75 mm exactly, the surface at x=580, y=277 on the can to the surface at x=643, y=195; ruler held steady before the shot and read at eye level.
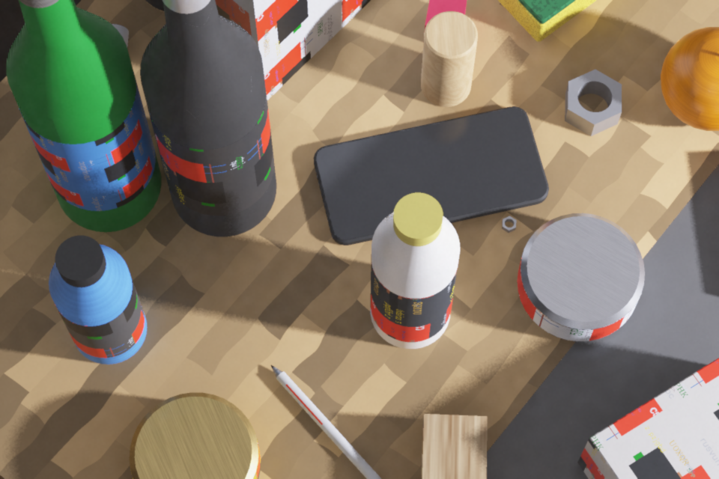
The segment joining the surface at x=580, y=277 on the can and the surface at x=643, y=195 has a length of 75 mm.
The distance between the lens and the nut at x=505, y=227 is 931 mm.
